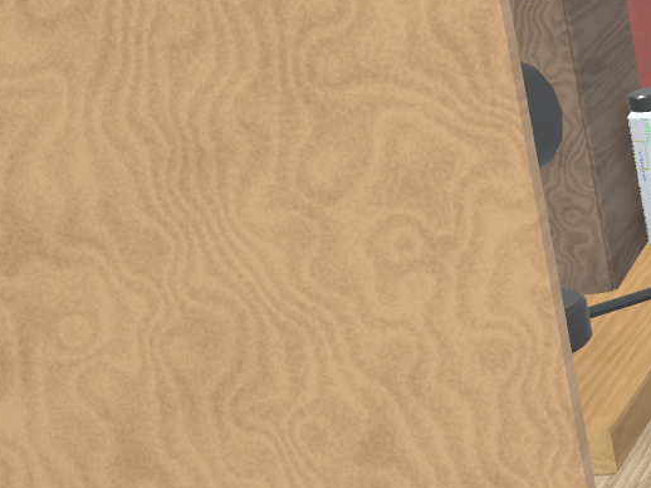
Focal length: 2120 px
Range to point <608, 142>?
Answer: 1.84 m.
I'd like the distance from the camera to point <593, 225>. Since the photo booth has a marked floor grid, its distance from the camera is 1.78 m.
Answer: 1.78 m.
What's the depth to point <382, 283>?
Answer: 1.3 m.
